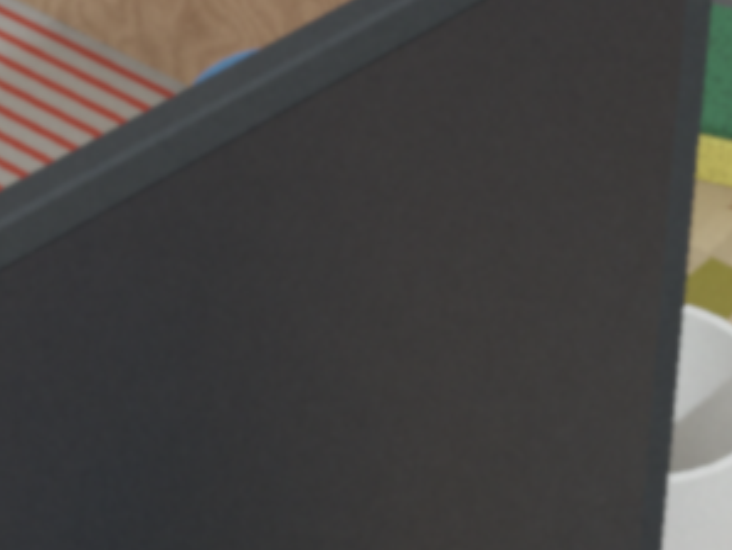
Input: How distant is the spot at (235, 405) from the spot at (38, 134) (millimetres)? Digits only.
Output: 1883
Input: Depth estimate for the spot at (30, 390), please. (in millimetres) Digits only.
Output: 614
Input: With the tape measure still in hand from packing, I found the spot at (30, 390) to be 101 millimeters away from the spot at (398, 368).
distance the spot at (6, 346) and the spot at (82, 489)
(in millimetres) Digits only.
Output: 44
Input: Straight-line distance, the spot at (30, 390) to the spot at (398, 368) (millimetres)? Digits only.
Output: 101
